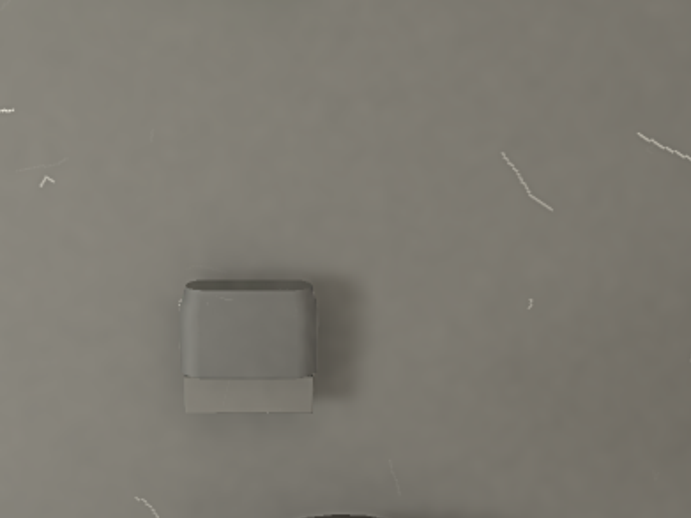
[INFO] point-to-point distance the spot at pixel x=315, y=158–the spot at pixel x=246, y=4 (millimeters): 40
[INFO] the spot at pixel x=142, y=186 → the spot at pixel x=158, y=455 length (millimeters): 71
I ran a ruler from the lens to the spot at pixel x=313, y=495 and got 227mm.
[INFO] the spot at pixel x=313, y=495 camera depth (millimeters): 227
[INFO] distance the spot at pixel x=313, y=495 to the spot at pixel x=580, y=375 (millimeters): 71
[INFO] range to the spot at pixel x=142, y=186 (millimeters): 207
